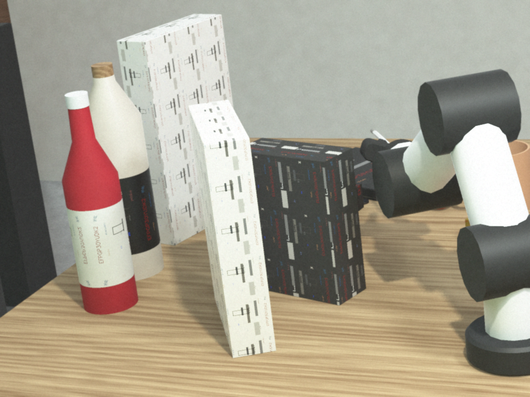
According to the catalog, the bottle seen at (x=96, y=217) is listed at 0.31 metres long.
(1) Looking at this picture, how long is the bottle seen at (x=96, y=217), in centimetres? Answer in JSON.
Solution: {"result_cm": 31}
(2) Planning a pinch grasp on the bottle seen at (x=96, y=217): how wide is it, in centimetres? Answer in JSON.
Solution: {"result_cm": 8}
